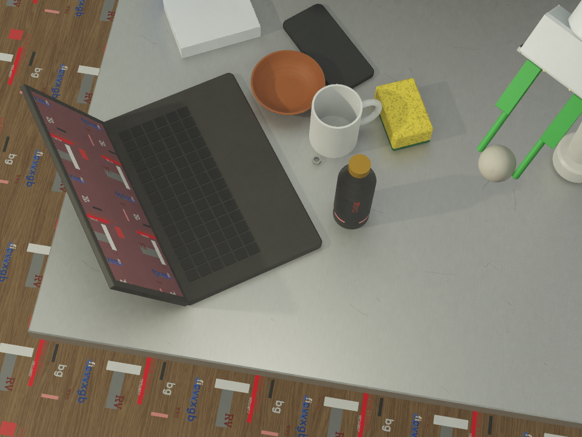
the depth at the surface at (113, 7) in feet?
8.4 feet
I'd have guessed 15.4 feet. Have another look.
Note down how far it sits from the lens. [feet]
8.4 feet
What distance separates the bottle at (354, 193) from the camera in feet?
5 feet
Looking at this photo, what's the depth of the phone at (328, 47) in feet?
5.7 feet
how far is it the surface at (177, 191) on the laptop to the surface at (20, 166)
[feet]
2.9 feet
